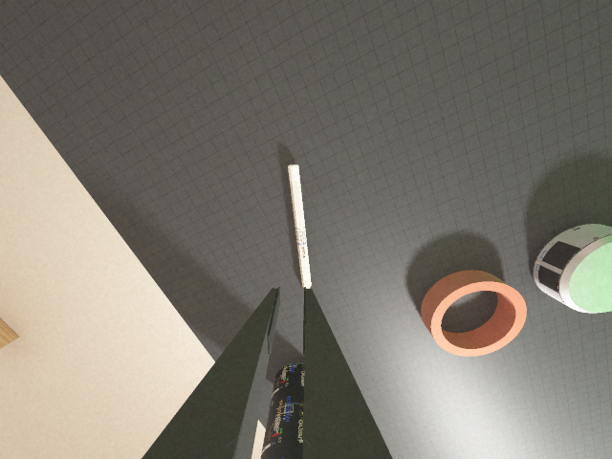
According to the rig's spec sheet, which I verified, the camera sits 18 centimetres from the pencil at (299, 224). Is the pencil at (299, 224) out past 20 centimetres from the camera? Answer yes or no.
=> No.
